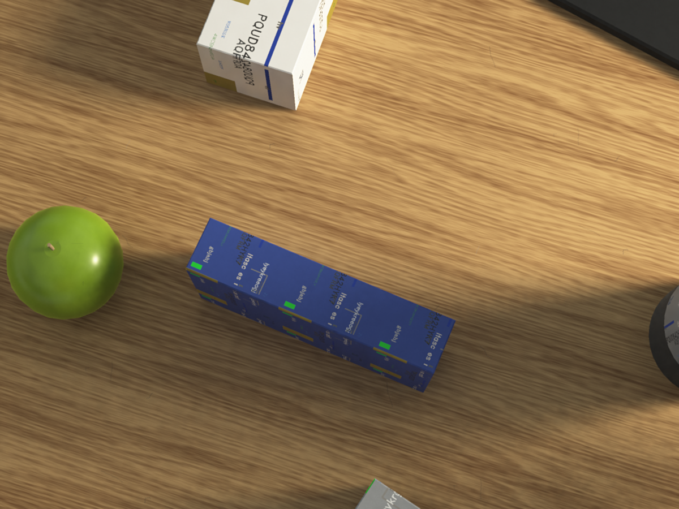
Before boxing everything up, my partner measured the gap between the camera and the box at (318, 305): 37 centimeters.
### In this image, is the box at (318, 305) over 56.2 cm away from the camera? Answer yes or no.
No.

